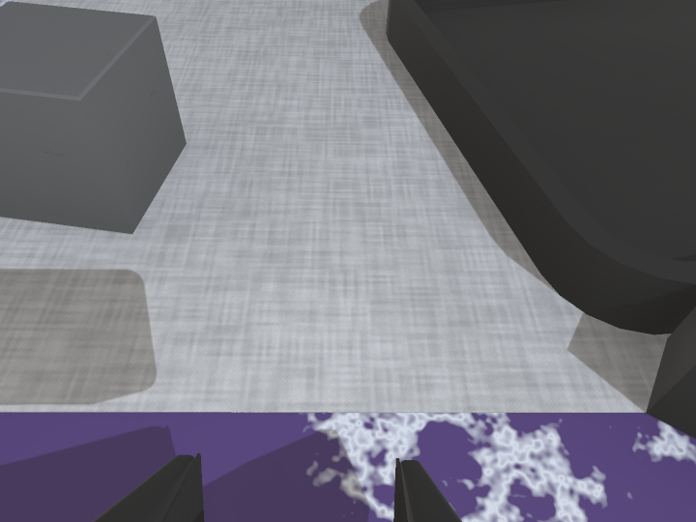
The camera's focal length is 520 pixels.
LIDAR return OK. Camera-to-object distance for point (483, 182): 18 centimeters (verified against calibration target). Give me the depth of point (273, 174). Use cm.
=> 18.2 centimeters
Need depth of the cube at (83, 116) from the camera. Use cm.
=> 12.9 centimeters
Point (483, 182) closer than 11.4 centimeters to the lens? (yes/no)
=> no
